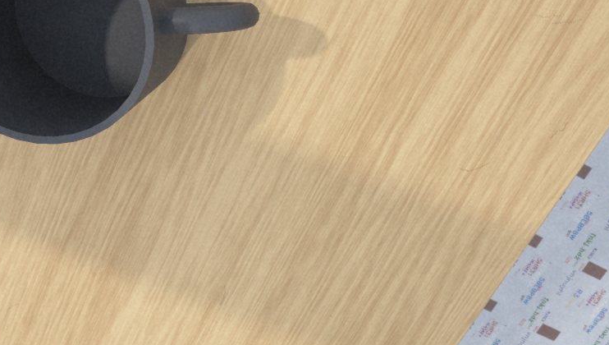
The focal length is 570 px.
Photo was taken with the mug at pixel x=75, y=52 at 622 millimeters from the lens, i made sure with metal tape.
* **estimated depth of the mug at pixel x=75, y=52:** 622 millimeters.
